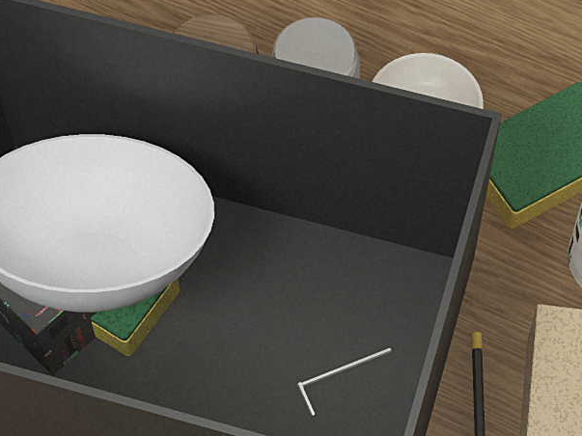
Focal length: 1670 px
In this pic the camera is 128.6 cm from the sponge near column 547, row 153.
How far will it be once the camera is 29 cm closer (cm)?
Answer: 99.6 cm
